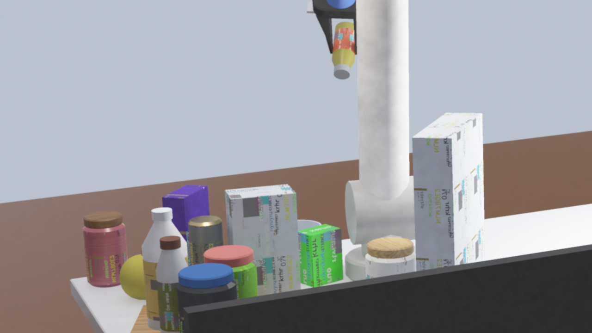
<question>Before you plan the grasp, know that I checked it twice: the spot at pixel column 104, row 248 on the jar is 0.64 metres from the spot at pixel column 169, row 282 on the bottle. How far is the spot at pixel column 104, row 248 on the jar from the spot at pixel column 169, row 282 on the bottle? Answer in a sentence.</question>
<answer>The straight-line distance between the spot at pixel column 104, row 248 on the jar and the spot at pixel column 169, row 282 on the bottle is 0.64 metres.</answer>
